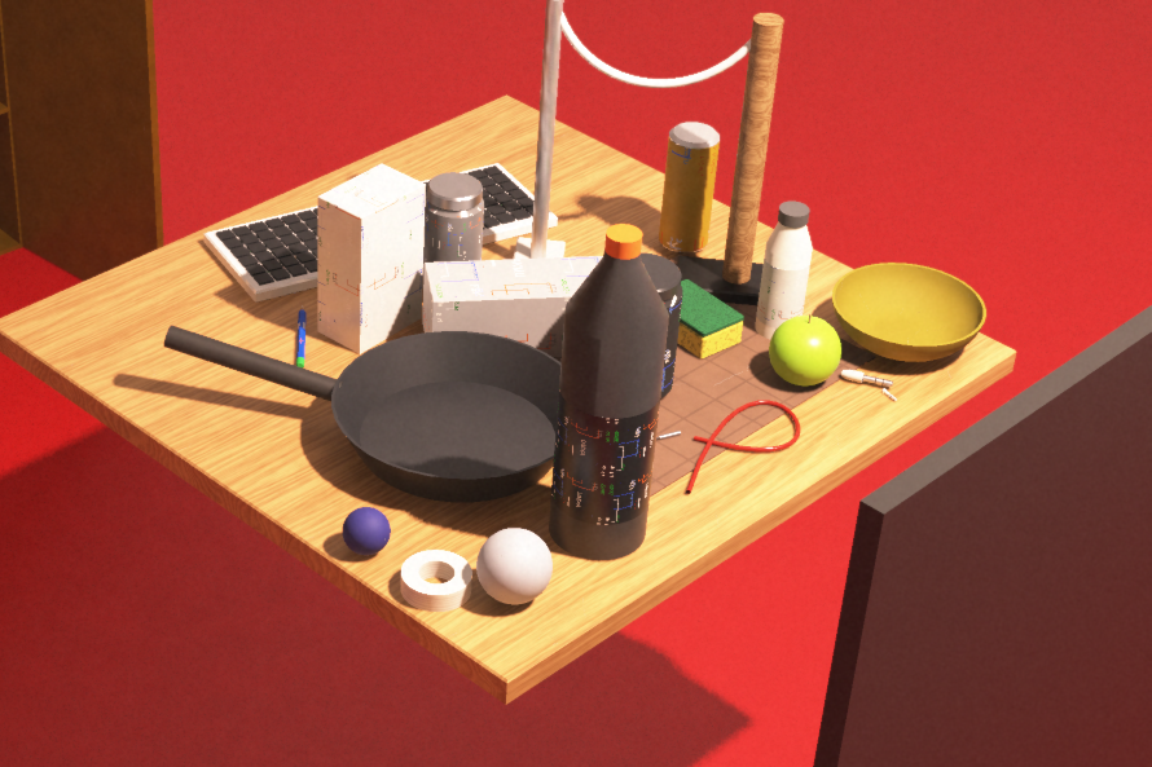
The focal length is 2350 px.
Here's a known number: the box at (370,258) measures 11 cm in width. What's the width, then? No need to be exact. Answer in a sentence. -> I'll go with the given 11 cm.
